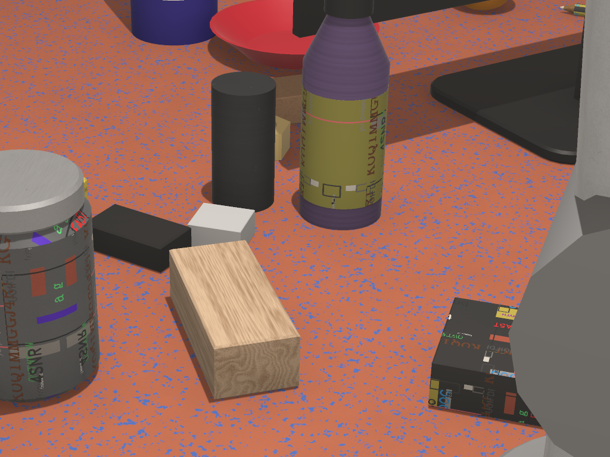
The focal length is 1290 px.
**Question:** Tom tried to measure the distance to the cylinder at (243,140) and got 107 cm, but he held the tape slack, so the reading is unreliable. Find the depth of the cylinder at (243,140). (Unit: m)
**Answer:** I'd say 0.808 m.

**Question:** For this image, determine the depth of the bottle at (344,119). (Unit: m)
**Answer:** About 0.78 m from the camera.

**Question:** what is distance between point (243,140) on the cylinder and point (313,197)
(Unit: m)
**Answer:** ~0.057 m

